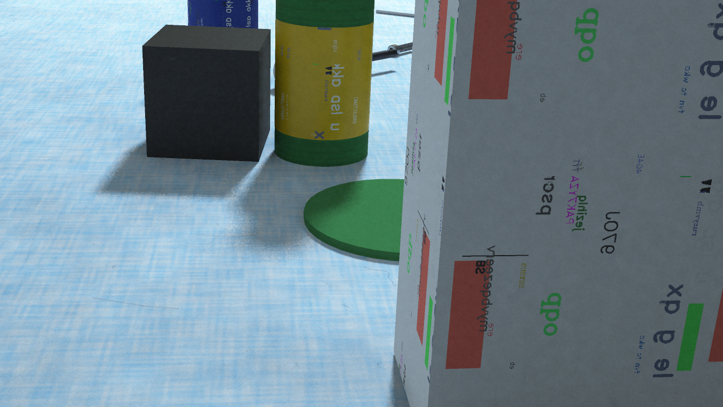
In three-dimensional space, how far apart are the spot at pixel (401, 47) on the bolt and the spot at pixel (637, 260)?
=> 54.6 cm
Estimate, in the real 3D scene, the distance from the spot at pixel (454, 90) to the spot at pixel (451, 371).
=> 8.1 cm
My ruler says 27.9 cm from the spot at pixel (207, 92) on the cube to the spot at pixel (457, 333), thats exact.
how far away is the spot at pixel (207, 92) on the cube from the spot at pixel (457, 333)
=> 27.9 cm
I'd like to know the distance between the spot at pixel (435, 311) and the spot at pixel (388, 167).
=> 26.2 cm
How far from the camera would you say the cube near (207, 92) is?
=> 49.8 cm
